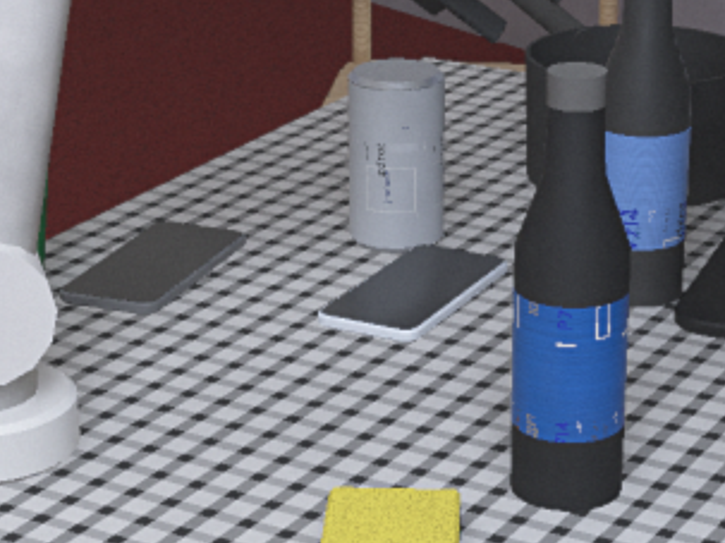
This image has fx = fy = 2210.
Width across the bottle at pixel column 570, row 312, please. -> 57 millimeters
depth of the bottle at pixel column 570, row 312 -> 1117 millimeters
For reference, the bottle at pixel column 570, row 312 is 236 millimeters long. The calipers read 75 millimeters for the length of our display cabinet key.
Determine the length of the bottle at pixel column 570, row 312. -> 236 millimeters
